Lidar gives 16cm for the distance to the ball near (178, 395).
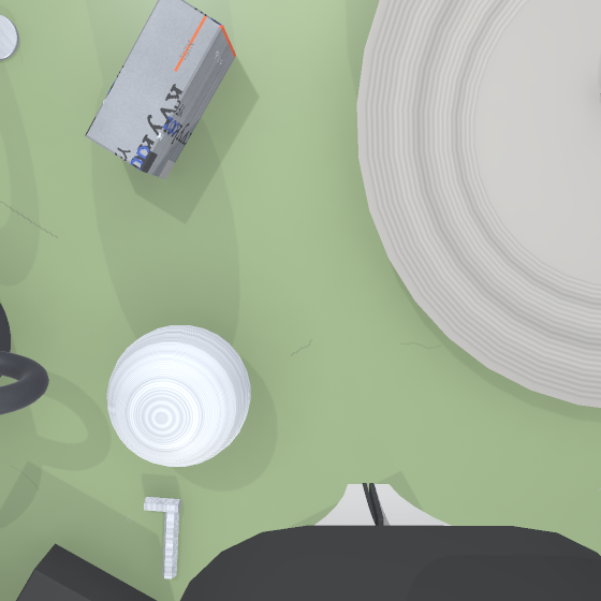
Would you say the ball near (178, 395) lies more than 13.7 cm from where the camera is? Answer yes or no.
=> Yes
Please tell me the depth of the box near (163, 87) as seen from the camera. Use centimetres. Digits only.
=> 16.4
